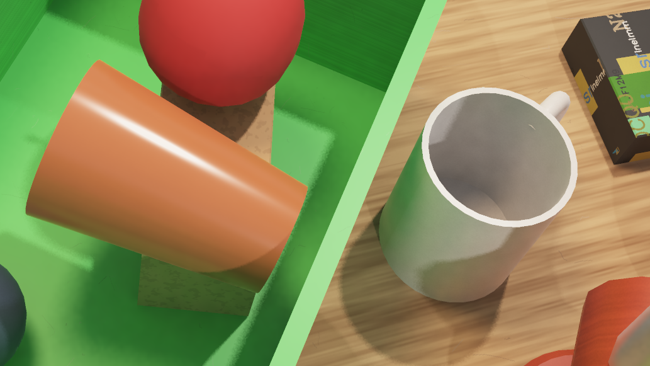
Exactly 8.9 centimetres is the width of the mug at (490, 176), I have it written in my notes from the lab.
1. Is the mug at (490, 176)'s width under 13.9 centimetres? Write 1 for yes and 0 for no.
1
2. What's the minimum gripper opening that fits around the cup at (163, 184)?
7.5 centimetres
